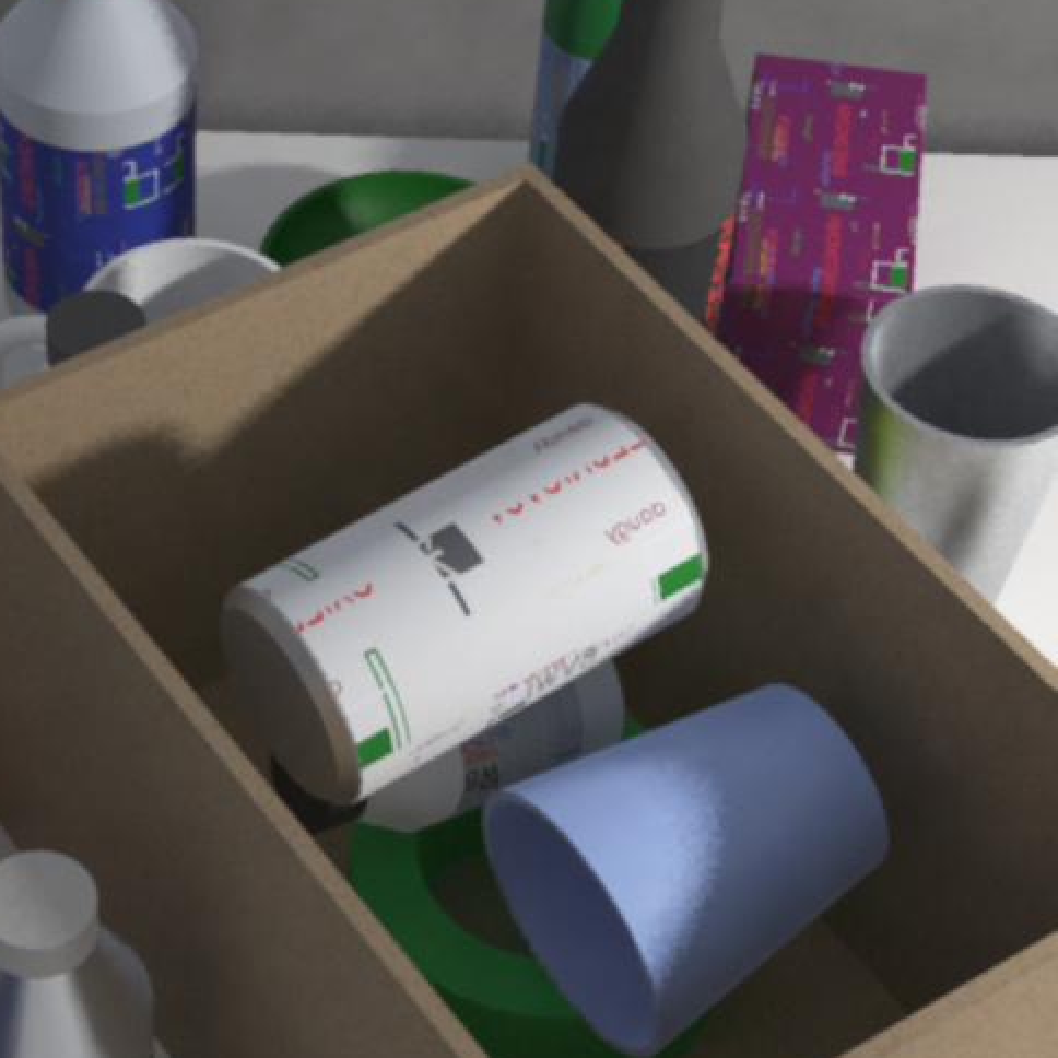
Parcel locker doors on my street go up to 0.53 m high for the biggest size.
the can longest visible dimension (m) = 0.13
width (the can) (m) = 0.06
